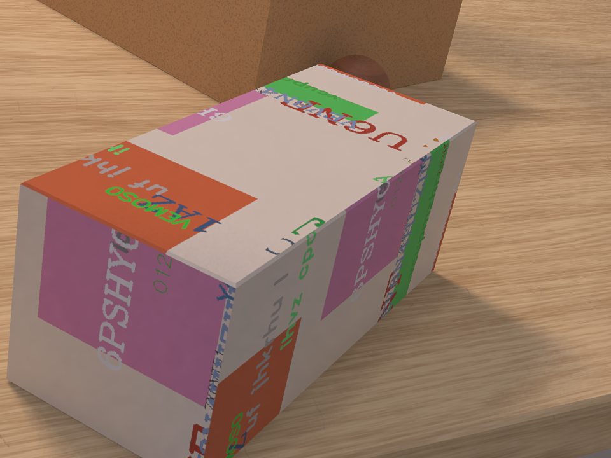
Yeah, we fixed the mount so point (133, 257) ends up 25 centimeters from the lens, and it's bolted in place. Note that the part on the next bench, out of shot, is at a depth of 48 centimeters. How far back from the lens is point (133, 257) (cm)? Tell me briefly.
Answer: Depth: 25 centimetres.
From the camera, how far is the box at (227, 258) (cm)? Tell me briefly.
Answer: That's 24.7 centimetres.
